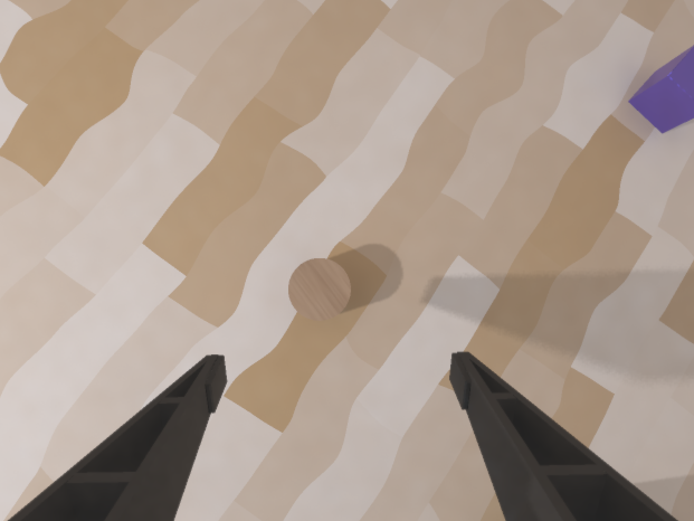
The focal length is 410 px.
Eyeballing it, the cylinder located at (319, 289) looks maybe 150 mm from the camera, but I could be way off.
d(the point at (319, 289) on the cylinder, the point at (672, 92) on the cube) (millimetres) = 205
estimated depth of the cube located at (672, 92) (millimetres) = 208
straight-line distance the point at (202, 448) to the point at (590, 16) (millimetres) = 309
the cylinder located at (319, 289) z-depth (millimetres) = 178
